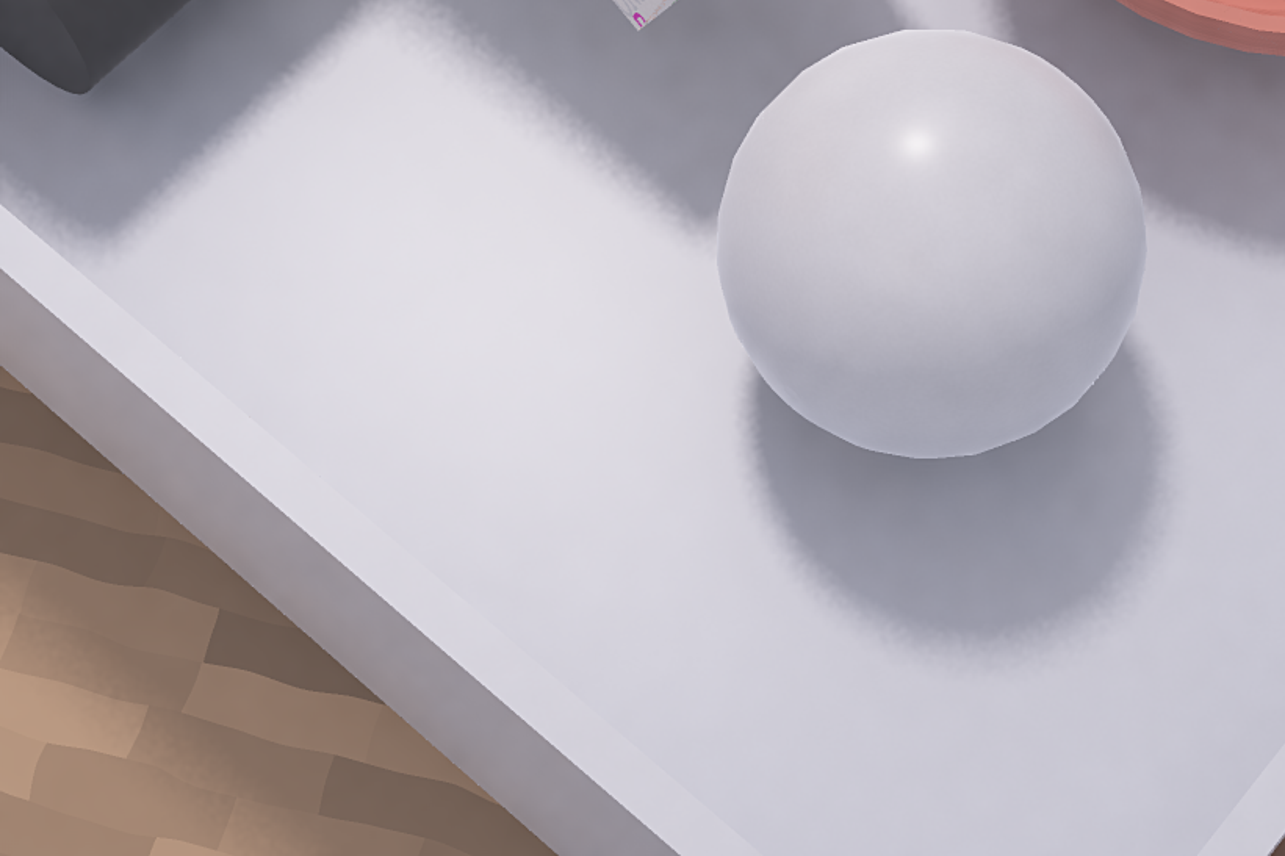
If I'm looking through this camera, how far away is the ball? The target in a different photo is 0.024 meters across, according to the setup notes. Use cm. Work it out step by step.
Real size ≈ 6.5 cm
Endpoints: (717, 244), (1146, 244)
Size in the image = 1146 − 717 = 429 px
Focal length ≈ 2610 px
Depth = focal length × real size ÷ size in the image = 2610 × 6.5 ÷ 429 = 39.5 cm
